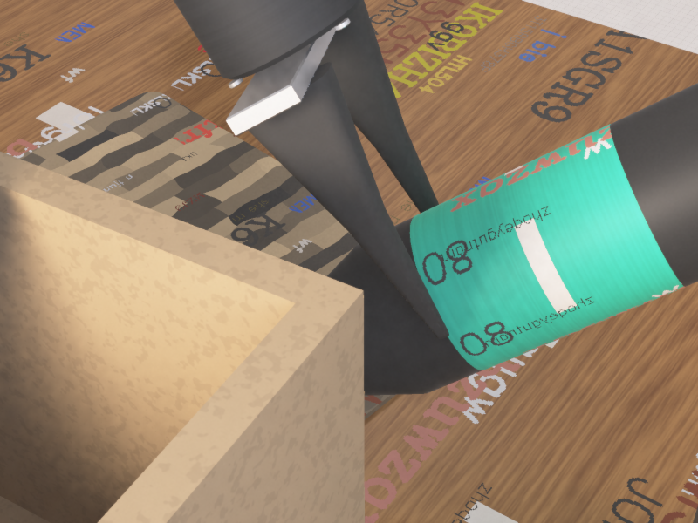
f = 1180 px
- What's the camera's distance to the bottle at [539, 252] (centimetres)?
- 38.1 centimetres
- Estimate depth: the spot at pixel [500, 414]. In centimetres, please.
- 49.1 centimetres
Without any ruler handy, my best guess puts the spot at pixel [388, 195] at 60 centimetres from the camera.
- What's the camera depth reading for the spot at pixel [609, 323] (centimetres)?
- 53.1 centimetres
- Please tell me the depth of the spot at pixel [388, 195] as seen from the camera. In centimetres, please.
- 60.4 centimetres
